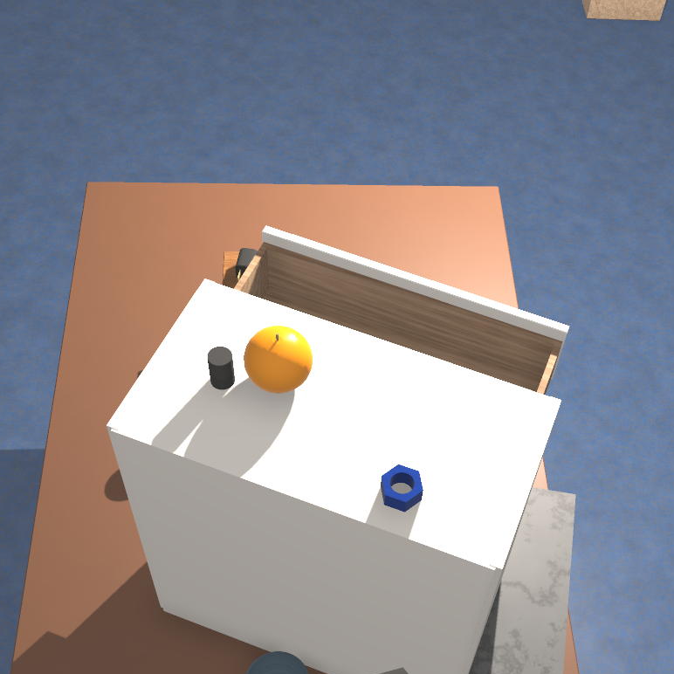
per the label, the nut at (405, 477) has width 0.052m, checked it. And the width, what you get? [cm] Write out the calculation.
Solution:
Real span ≈ 5.2 cm (as stated)
Answer: 5.2 cm
